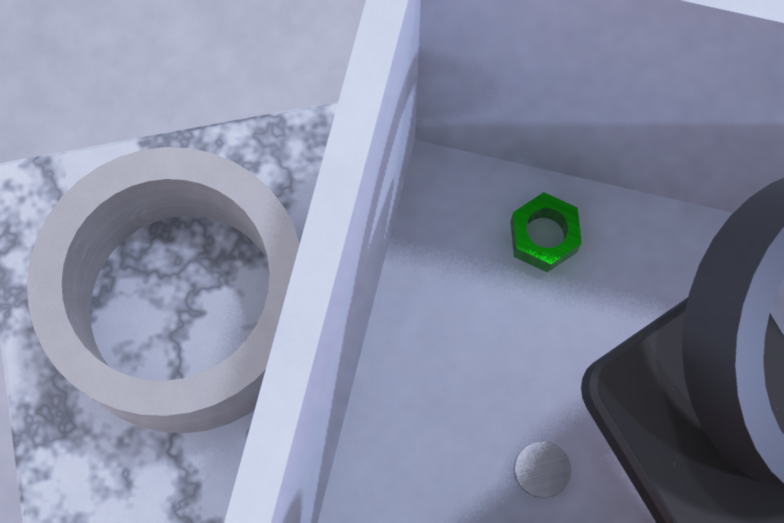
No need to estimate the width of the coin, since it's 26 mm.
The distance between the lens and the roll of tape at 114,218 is 634 mm.
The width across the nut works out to 35 mm.
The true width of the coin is 26 mm.
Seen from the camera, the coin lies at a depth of 630 mm.
